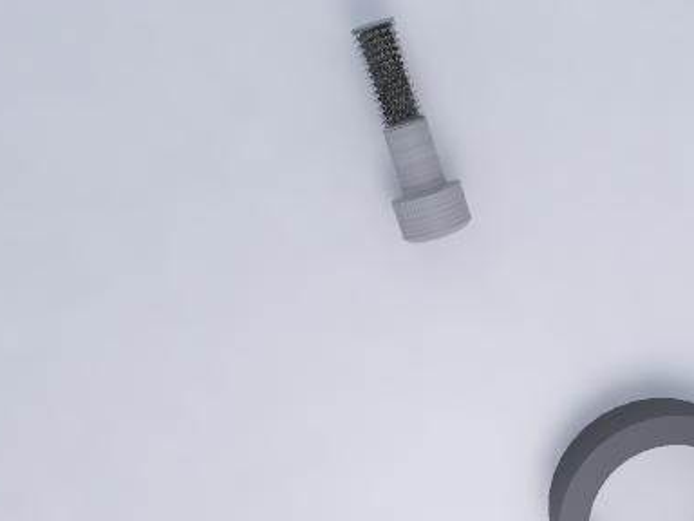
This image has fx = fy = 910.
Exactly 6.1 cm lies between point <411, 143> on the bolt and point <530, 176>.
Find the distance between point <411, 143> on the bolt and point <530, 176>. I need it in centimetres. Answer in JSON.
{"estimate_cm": 6.1}
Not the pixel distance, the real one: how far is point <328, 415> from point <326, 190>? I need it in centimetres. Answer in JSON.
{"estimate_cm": 10.1}
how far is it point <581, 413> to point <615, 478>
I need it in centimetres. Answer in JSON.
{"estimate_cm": 3.7}
